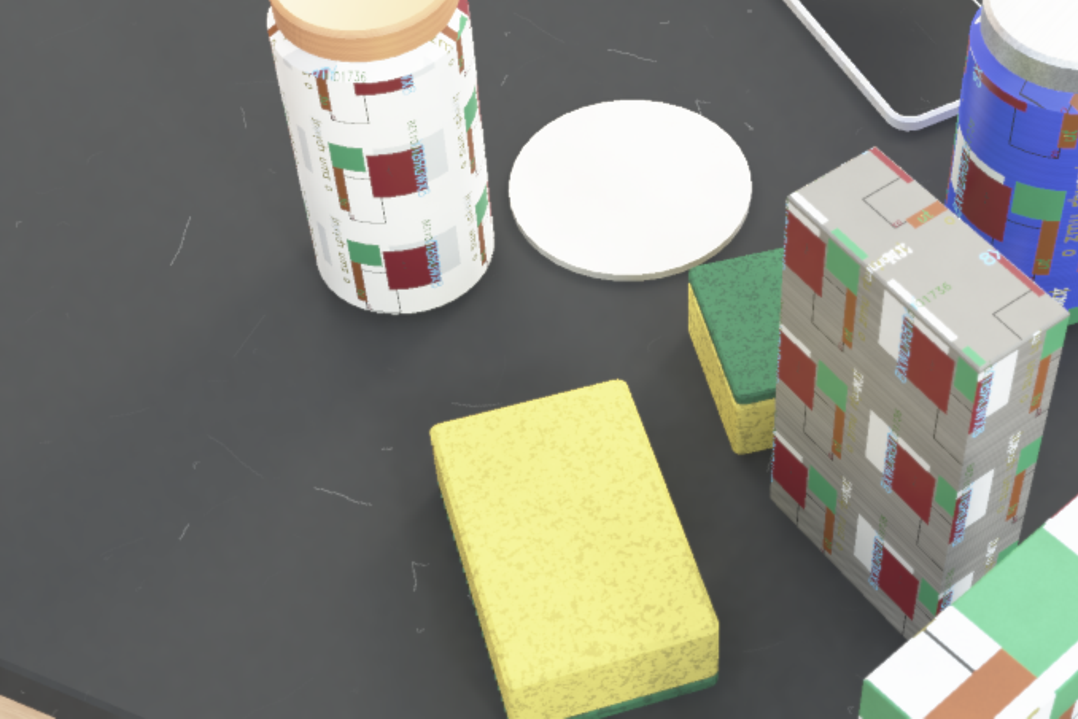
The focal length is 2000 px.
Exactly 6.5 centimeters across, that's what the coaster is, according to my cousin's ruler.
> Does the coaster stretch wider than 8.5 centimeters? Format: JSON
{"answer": false}
